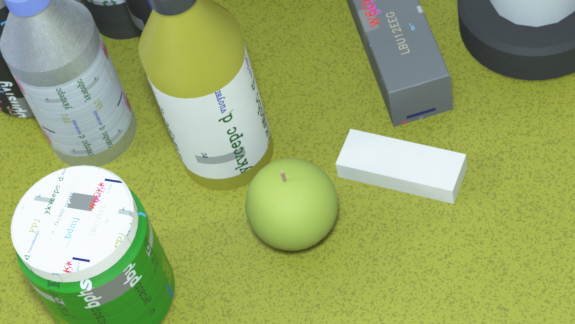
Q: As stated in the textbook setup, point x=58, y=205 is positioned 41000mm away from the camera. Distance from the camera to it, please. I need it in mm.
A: That 41000mm doesn't fit this picture. I'd estimate 784mm.
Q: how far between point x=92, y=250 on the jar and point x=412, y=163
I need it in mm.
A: Approximately 230mm
